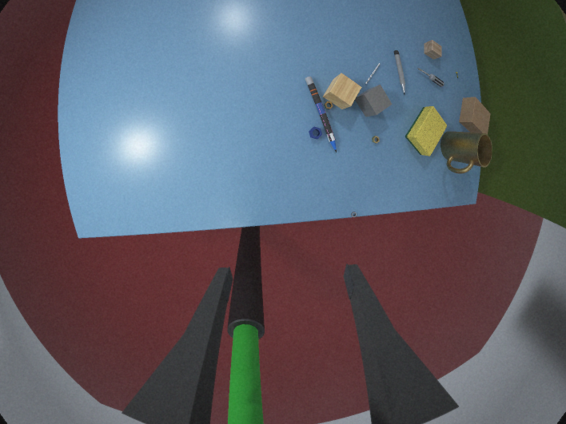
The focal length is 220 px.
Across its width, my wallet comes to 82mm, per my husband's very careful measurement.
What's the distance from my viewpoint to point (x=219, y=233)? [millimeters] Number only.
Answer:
1191
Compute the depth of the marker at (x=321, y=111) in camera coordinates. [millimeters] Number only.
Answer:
330
